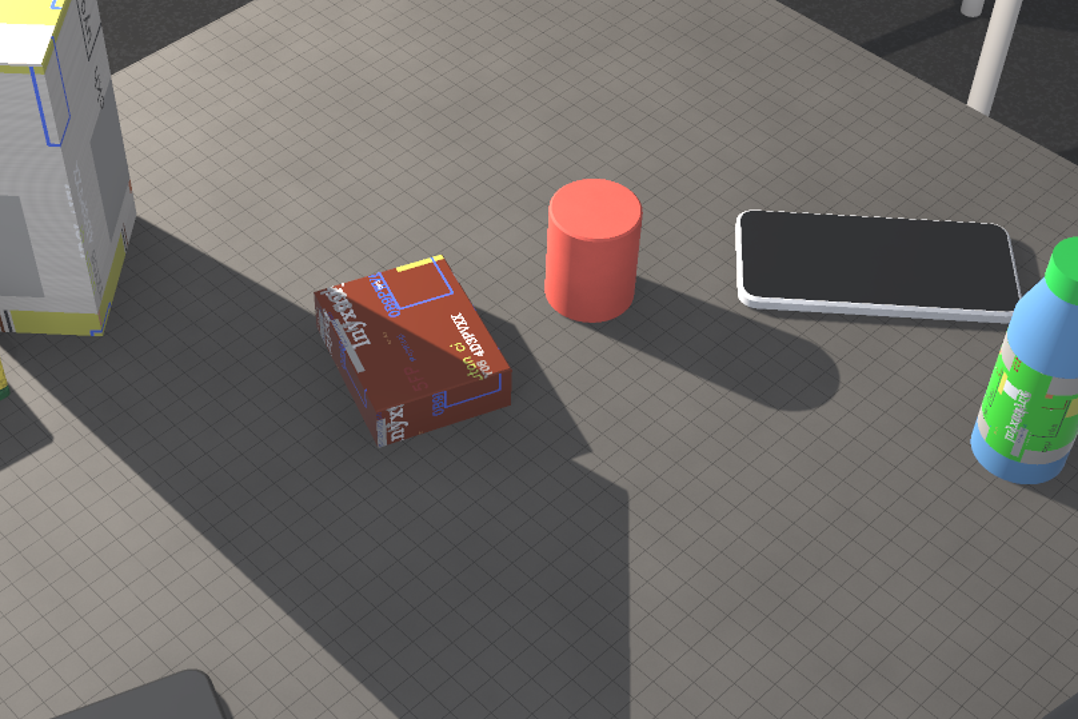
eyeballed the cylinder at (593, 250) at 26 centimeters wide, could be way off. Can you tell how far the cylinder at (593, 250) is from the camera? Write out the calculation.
Actual size ≈ 4.5 cm
Endpoints: (548, 248), (638, 253)
Apparent size = √((638 - 548)² + (253 - 248)²) = 90 px
Focal length ≈ 1710 px
Distance from the camera = focal length · actual size / apparent size = 1710 · 4.5 / 90 = 85.5 cm
